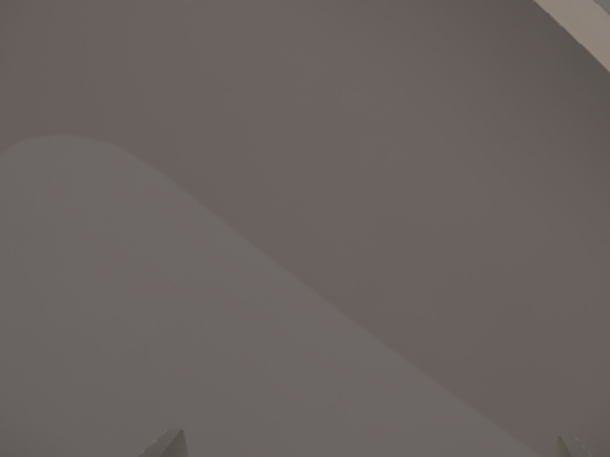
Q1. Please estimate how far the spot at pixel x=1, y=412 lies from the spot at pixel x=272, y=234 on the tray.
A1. 105 mm

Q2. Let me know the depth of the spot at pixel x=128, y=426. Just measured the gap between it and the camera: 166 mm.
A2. 166 mm

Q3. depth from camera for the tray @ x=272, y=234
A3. 144 mm

